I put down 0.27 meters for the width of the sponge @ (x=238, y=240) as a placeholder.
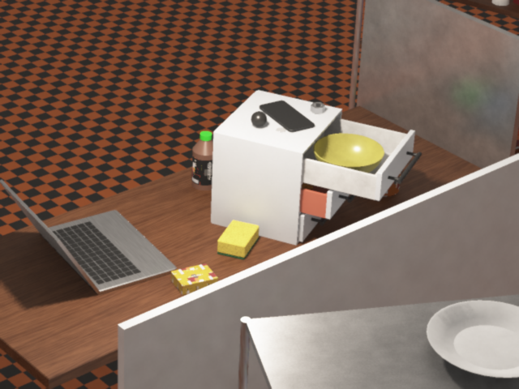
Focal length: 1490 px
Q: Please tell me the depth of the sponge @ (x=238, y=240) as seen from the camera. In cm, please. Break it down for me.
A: Physical size ~ 8.8 cm
Edge pixels: (221, 236), (255, 243)
Size in pixels = sqrt((255 - 221)**2 + (243 - 236)**2) = 35 px
Distance = focal length * physical size / size in pixels = 1490 * 8.8 / 35 = 374.6 cm
